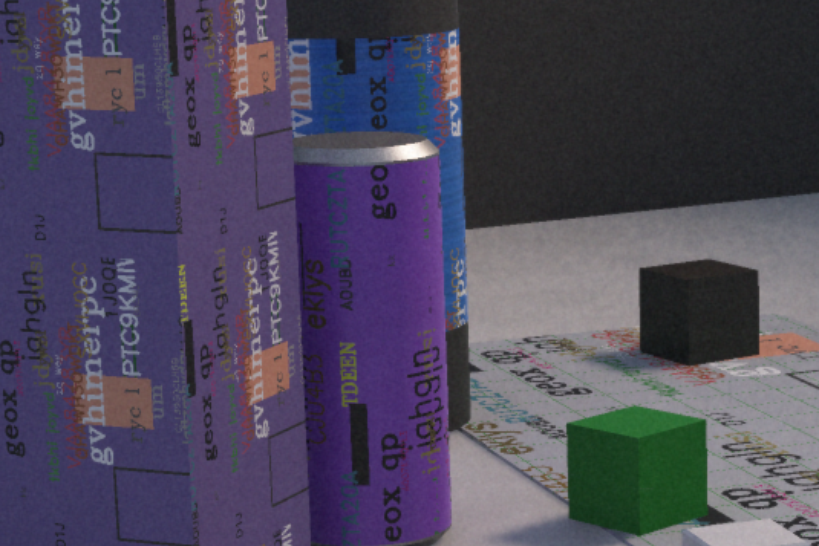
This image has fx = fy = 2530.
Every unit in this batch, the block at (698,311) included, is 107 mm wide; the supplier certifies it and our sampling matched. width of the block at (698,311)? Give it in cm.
10.7 cm
